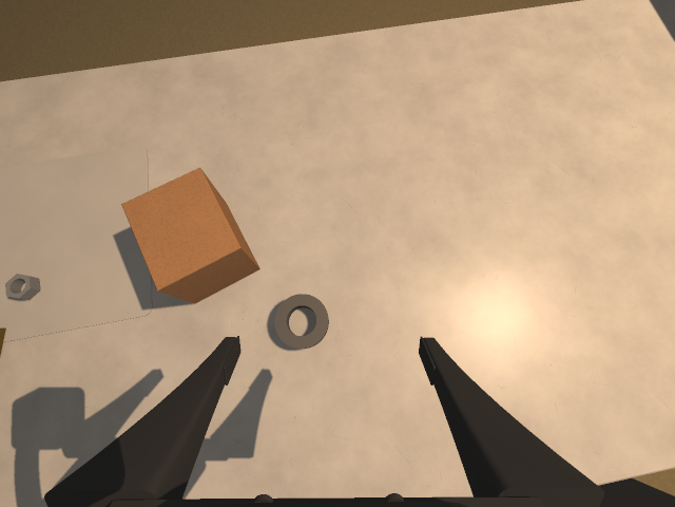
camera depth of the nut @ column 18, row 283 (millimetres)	372
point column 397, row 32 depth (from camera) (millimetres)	490
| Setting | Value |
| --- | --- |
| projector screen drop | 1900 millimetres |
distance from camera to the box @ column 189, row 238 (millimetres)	307
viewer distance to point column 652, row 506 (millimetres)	716
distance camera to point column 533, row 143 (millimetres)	436
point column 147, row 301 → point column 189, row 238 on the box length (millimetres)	122
